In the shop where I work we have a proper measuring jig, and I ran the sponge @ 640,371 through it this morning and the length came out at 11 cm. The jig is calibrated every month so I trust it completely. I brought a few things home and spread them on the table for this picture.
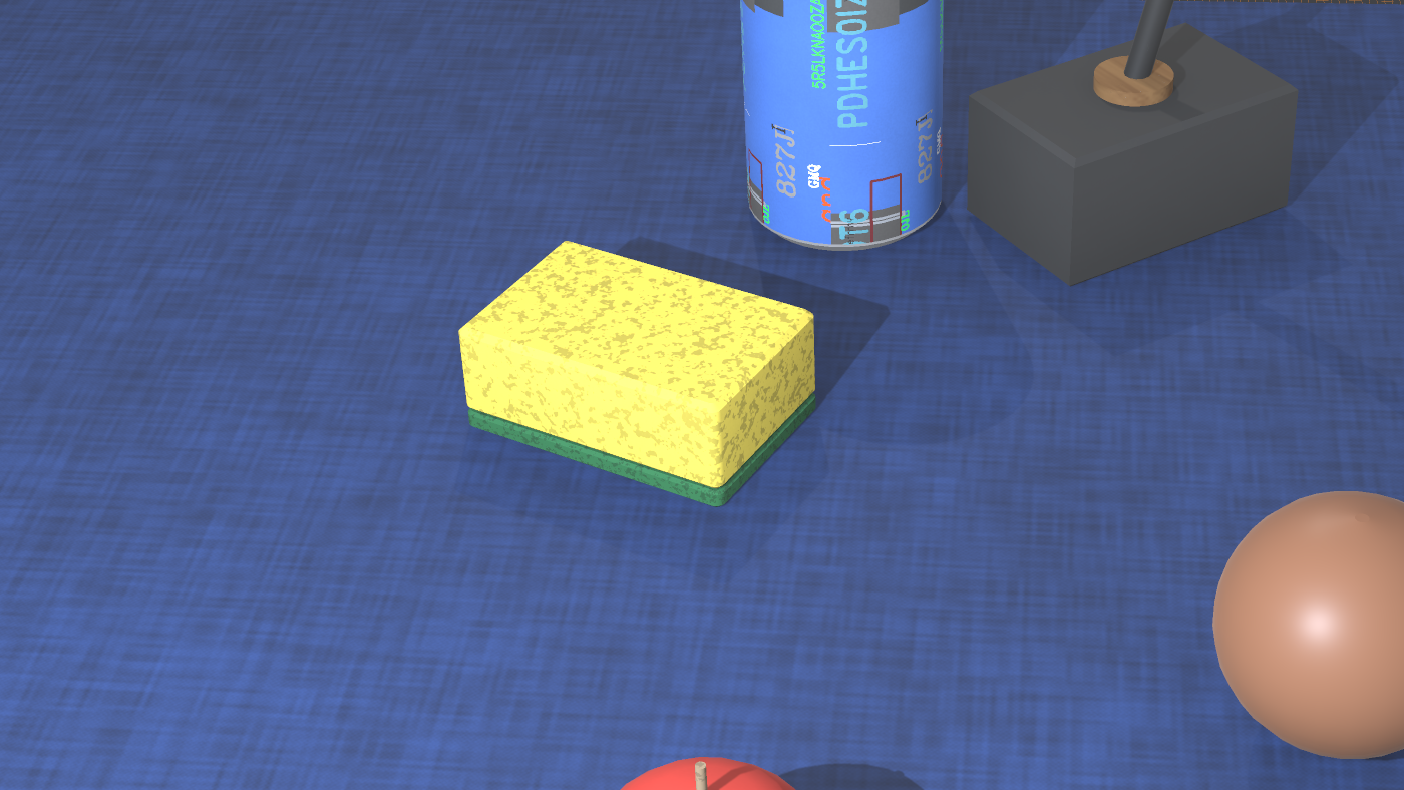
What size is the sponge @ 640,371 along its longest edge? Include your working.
Actual span ≈ 11.0 cm, as given
No estimate is needed, so the answer is 11.0 cm.
